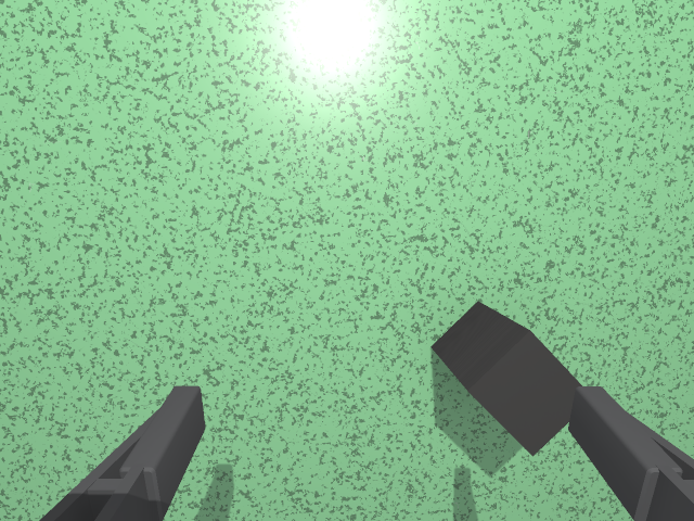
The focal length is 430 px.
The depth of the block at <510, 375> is 16.3 centimetres.
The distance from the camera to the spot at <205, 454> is 21.2 centimetres.
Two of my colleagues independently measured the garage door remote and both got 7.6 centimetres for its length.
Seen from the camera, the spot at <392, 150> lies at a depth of 20.1 centimetres.
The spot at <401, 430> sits 21.8 centimetres from the camera.
